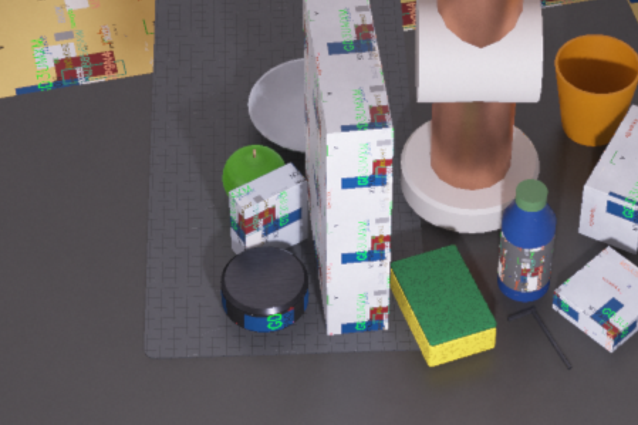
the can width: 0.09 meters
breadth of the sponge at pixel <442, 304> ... 0.08 meters
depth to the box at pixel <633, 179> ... 2.36 meters
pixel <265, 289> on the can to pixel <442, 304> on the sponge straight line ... 0.19 meters
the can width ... 0.09 meters
